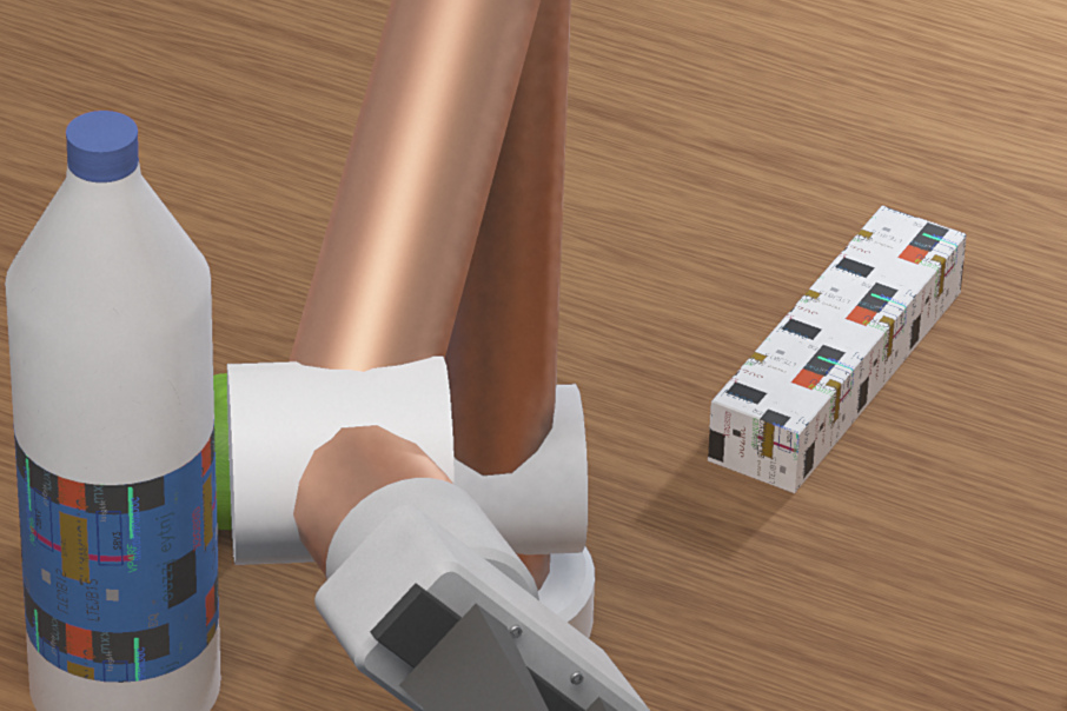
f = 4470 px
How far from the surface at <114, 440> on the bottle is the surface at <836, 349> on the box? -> 0.44 meters.
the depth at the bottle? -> 1.91 meters.
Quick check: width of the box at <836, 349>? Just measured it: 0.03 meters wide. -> 0.03 meters.
